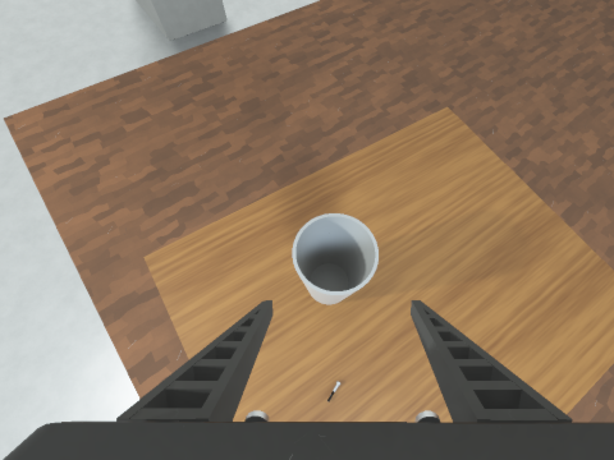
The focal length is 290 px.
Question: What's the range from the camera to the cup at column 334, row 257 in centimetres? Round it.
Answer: 34

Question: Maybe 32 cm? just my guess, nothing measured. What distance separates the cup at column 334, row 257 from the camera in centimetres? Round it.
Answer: 34

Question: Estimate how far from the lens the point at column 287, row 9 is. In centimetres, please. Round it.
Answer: 175

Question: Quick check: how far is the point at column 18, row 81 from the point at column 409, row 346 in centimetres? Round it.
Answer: 204

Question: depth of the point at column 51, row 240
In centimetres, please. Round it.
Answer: 118

